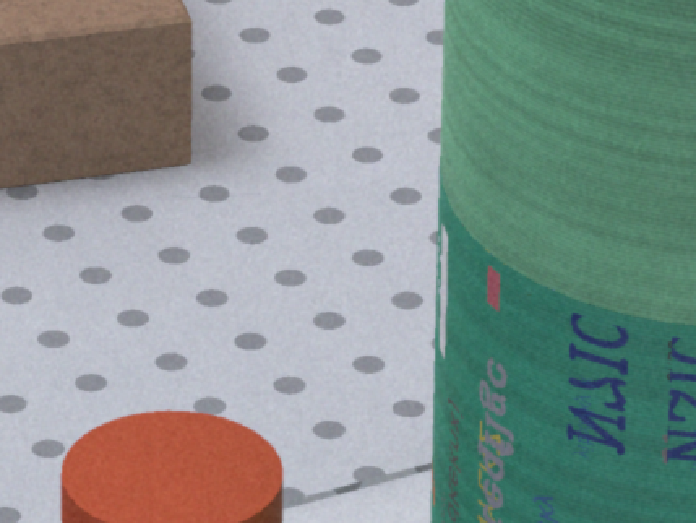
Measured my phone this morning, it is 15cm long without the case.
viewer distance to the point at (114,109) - 142.2cm
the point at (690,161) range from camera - 110.9cm
